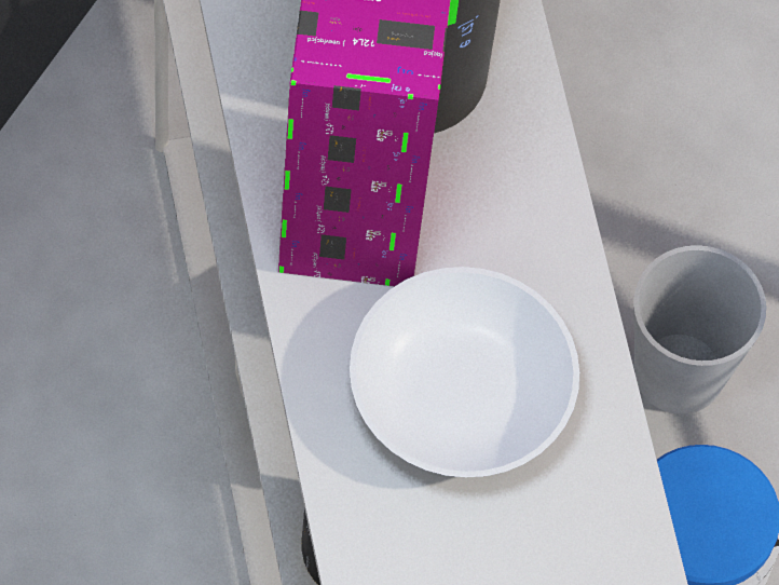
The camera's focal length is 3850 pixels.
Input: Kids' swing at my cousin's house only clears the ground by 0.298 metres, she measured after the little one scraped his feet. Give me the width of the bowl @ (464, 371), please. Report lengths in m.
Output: Around 0.11m
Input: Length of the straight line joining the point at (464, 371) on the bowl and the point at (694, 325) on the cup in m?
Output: Around 0.45m
